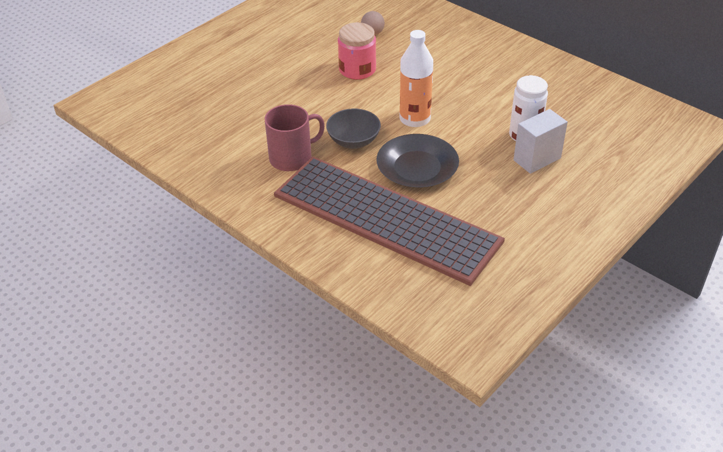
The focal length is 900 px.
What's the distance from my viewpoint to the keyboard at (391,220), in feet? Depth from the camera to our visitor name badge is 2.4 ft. 5.5
